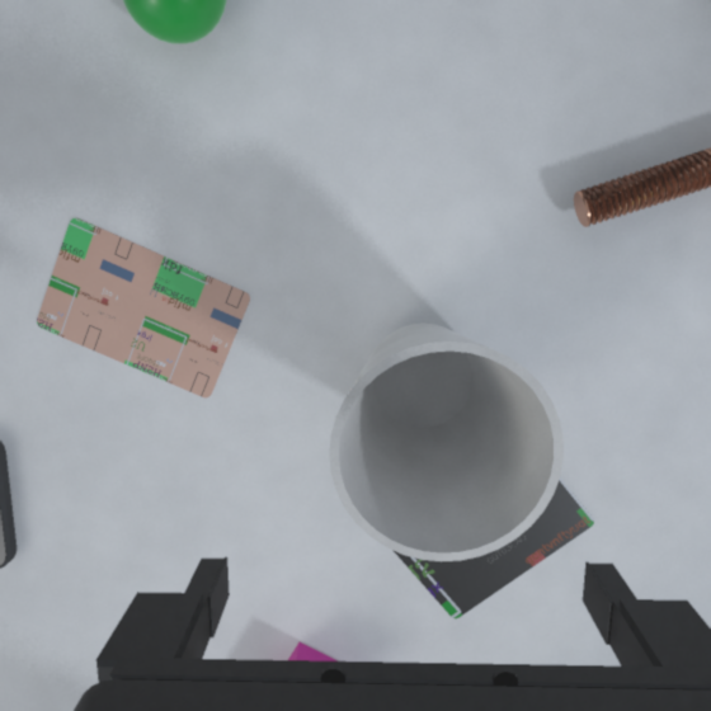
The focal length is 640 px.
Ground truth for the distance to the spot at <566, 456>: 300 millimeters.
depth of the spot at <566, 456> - 300 millimeters
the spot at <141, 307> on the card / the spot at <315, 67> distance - 129 millimeters
